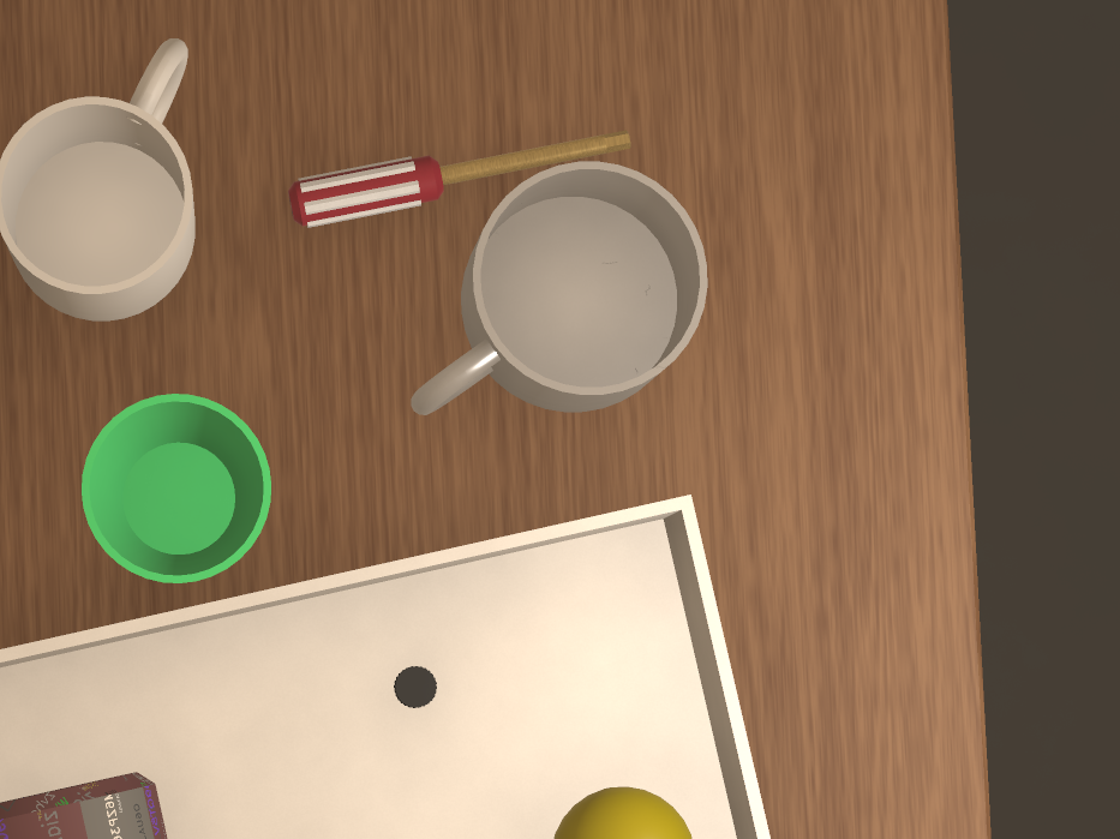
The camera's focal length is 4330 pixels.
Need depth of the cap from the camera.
1.72 m
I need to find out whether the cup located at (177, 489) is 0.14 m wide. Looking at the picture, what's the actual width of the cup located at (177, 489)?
0.07 m
